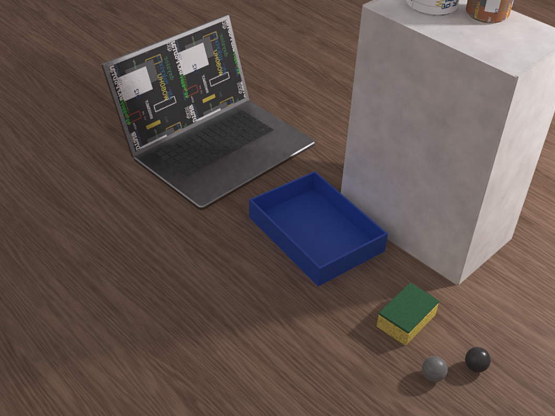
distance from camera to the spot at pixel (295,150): 1674 millimetres
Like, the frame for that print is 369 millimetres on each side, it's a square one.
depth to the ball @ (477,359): 1208 millimetres
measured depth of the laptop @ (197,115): 1728 millimetres
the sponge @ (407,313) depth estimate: 1278 millimetres
